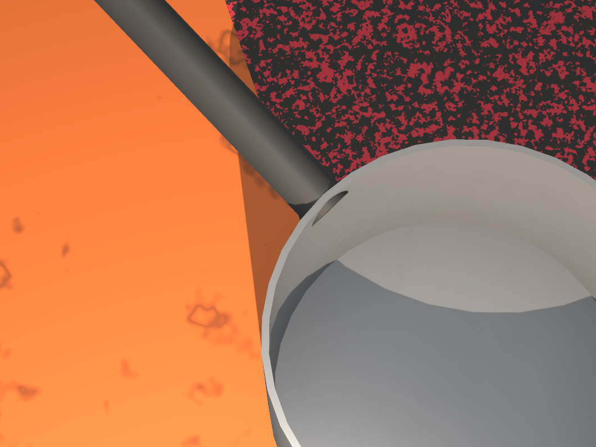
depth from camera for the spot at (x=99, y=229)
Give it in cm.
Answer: 76.3 centimeters
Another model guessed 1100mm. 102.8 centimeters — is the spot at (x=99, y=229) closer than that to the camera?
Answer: yes
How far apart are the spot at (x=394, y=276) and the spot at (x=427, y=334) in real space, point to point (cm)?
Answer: 3.1 centimeters
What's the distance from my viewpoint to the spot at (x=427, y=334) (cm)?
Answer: 74.5 centimeters
